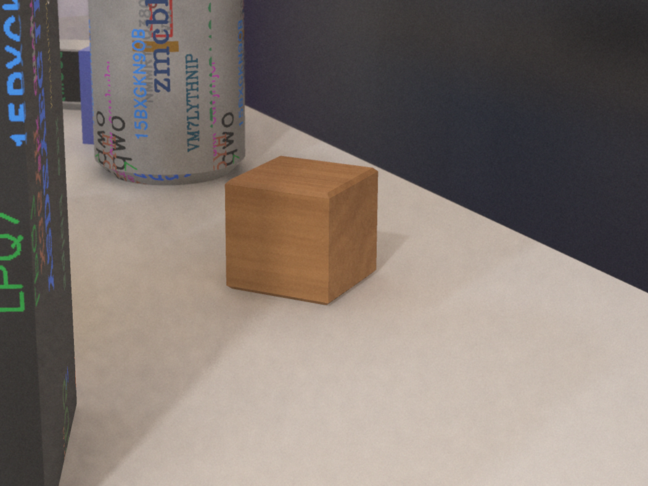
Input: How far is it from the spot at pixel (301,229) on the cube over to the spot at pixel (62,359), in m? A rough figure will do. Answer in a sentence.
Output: A string stretched from the spot at pixel (301,229) on the cube to the spot at pixel (62,359) would measure 0.12 m.
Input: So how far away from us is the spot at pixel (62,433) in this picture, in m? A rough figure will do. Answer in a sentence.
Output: Seen from the camera, the spot at pixel (62,433) lies at a depth of 0.35 m.
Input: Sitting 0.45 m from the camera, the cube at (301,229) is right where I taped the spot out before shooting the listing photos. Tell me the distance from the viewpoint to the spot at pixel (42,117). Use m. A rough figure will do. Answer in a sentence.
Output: The distance from the camera to the spot at pixel (42,117) is 0.32 m.
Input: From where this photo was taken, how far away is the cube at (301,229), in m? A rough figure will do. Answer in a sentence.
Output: The cube at (301,229) has a depth from the camera of 0.45 m.
